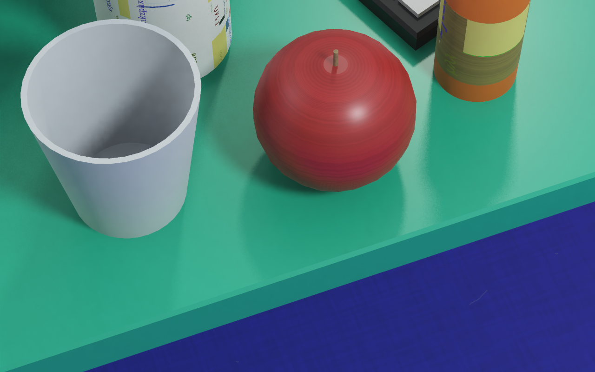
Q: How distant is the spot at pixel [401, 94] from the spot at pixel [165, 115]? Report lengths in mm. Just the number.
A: 123
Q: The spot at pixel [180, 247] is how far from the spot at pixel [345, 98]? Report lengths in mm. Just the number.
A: 117
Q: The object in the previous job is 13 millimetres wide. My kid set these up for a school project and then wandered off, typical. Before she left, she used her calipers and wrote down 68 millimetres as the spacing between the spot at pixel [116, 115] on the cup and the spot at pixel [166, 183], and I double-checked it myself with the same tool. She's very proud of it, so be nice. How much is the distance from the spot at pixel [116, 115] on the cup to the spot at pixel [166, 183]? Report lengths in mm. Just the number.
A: 68
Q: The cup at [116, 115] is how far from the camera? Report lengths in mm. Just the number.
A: 778
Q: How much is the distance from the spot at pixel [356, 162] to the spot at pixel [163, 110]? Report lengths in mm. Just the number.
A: 106
